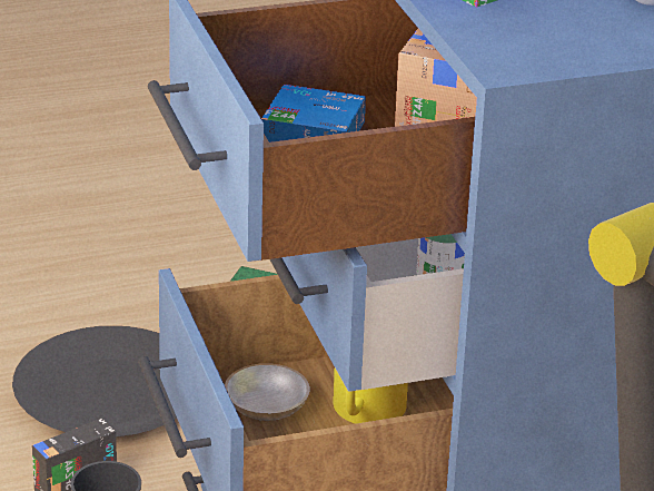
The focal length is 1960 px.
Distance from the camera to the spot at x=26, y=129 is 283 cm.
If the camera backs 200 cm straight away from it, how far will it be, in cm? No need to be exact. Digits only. 483
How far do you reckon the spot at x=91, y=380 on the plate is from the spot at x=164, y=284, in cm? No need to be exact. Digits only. 39
